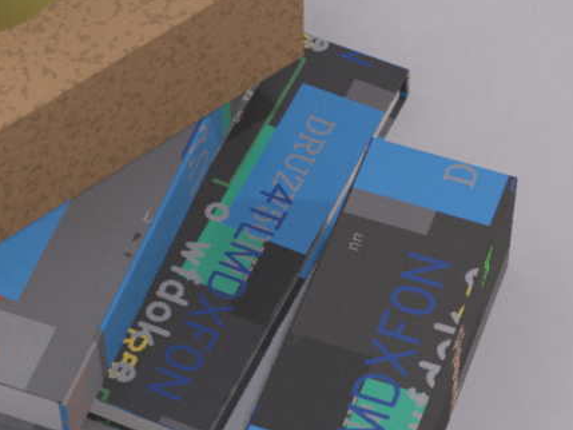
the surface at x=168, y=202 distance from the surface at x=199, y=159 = 2cm
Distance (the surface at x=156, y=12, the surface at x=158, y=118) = 3cm
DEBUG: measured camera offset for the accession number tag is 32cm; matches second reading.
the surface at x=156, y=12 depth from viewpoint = 61cm
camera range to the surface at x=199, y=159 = 65cm
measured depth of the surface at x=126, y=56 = 60cm
